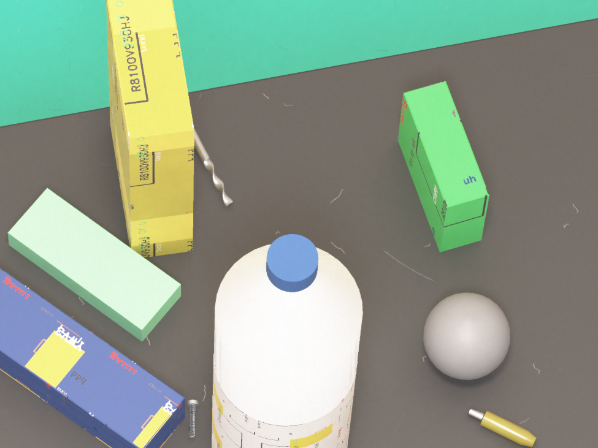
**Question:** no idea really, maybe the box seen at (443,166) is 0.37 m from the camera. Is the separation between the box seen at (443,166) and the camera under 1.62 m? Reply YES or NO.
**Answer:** NO

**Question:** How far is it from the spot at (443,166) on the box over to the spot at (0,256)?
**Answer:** About 0.3 m.

